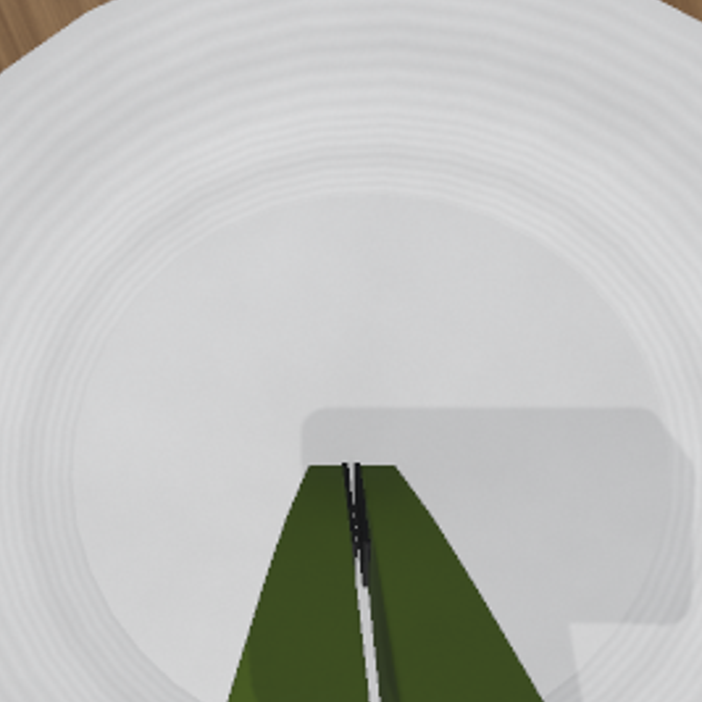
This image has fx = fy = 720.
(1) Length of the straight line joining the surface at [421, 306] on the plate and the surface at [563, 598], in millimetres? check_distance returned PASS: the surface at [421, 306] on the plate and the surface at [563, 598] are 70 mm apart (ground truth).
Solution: Straight line: 70 mm.
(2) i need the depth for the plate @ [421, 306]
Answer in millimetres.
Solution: 146 mm.
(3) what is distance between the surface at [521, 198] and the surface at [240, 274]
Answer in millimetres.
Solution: Straight line: 56 mm.
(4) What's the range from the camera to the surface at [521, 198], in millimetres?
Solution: 137 mm from the camera.
